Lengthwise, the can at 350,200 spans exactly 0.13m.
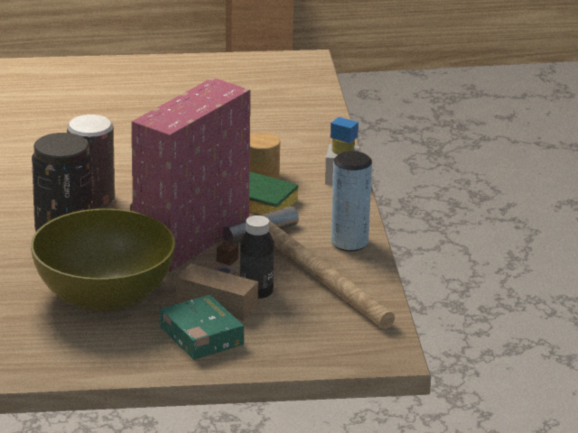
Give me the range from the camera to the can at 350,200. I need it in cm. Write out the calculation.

Actual size = 13.0 cm (as stated)
Edges: (349, 251), (353, 151)
Apparent size = √((353 - 349)² + (251 - 151)²) = 100 px
Focal length ≈ 2140 px
Distance = focal length × actual size / apparent size = 2140 × 13.0 / 100 = 278.2 cm
